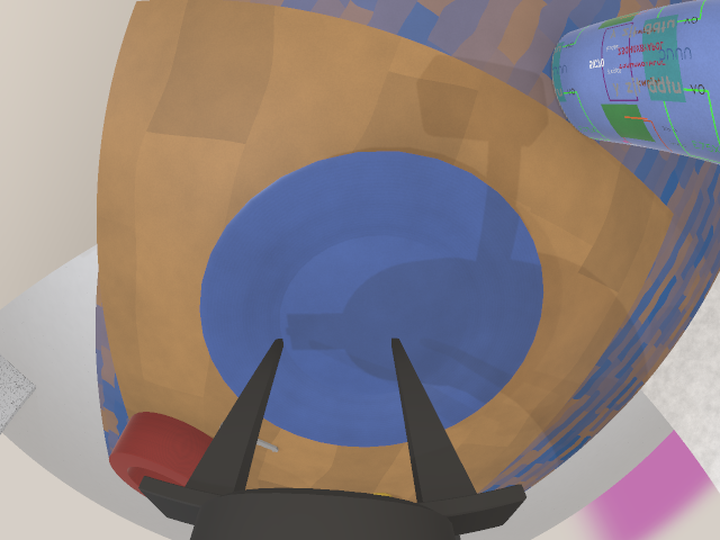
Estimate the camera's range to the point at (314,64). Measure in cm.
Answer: Around 11.9 centimetres
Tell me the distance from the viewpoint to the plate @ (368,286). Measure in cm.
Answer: Around 16.1 centimetres
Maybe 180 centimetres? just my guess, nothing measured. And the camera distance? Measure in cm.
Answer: Around 16.1 centimetres
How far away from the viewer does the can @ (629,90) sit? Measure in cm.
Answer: Around 7.3 centimetres
